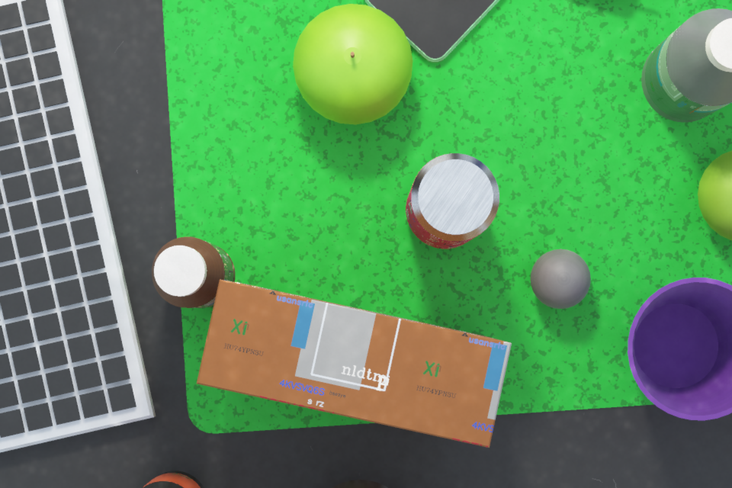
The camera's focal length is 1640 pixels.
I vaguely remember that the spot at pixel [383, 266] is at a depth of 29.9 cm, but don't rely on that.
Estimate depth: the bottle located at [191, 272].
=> ~96.9 cm.
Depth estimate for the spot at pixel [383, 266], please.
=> ~110.9 cm.
